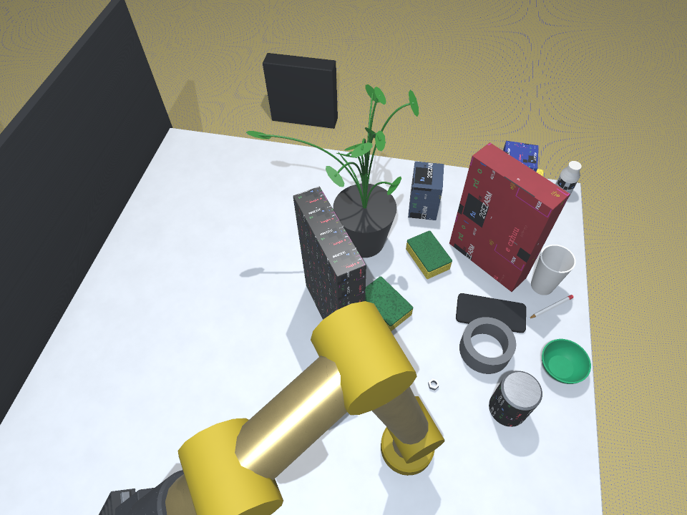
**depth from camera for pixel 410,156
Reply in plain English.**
Measured from the camera, pixel 410,156 is 2.537 m away.

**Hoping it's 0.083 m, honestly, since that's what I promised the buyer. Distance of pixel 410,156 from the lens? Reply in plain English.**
Along the camera's viewing axis, pixel 410,156 is 2.537 m out.

